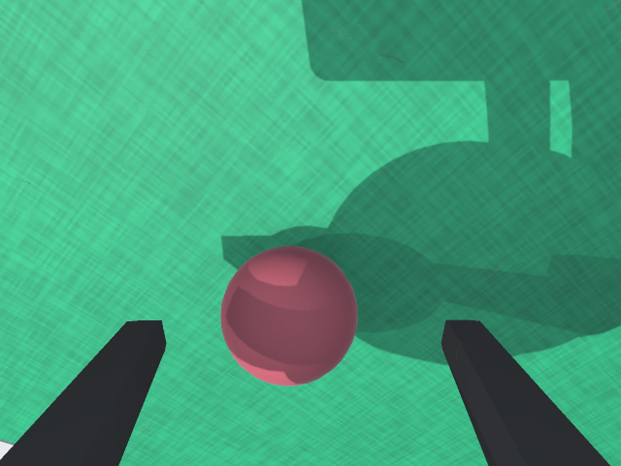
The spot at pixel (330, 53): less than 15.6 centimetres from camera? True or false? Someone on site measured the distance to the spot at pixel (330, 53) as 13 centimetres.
true
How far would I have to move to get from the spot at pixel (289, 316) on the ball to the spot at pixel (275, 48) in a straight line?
Taking depth into account, the spot at pixel (289, 316) on the ball and the spot at pixel (275, 48) are 8.7 centimetres apart.
